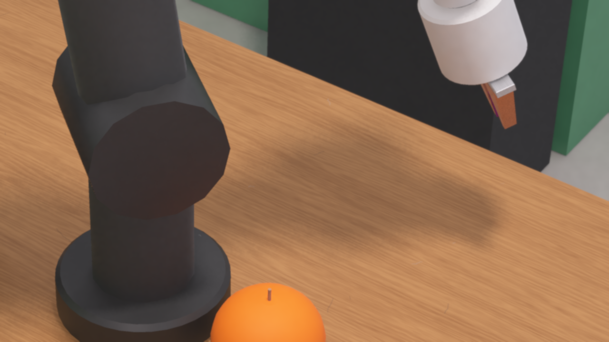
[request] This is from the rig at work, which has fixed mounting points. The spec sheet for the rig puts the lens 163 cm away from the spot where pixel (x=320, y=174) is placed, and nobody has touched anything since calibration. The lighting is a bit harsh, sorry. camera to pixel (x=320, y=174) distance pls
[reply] 163 cm
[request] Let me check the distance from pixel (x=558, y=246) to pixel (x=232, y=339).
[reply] 32 cm
